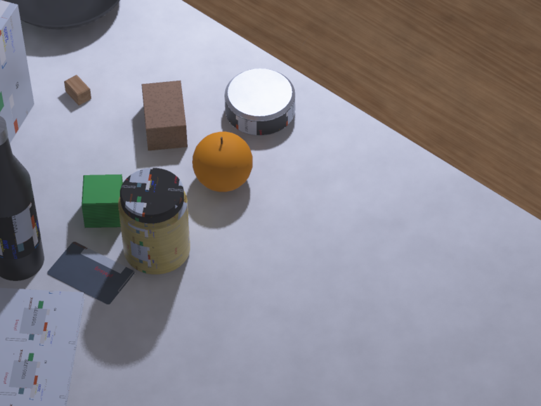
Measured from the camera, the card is 1.98 m away.
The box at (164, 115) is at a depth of 2.08 m.
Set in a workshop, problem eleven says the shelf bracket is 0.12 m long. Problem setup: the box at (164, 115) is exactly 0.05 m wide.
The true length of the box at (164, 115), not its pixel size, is 0.09 m.
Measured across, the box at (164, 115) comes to 0.05 m.
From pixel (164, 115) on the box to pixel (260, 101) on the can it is 0.12 m.
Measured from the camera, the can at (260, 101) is 2.22 m away.
